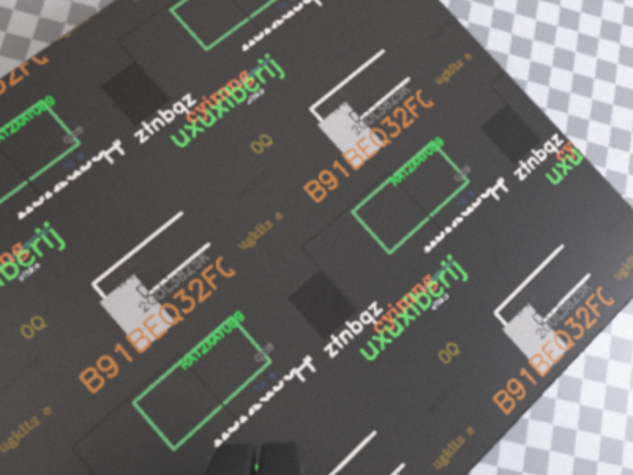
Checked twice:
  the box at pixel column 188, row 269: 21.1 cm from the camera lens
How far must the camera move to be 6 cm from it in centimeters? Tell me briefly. That would be 15.1 cm.
